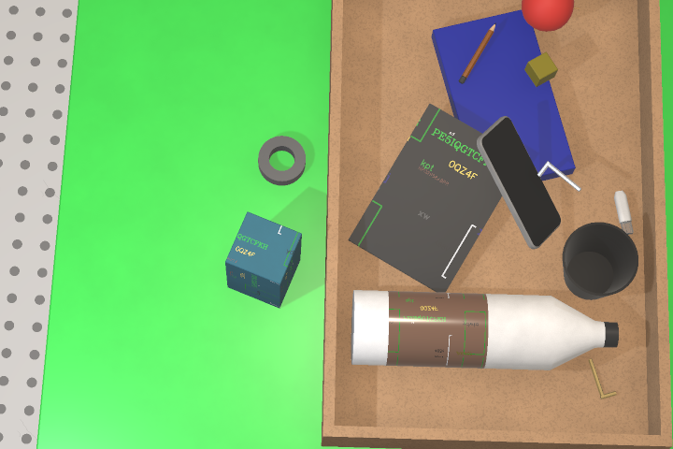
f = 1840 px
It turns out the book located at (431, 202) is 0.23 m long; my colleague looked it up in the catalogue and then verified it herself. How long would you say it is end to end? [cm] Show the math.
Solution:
Real span = 23.0 cm (from the question)
Answer: 23.0 cm
